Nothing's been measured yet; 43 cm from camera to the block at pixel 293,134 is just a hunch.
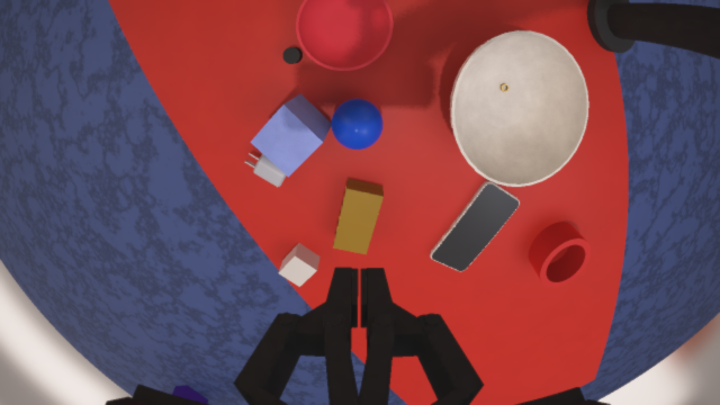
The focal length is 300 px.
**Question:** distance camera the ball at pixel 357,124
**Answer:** 29.4 cm

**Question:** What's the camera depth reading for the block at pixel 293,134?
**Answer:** 28 cm

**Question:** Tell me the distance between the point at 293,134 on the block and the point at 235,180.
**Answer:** 15.6 cm

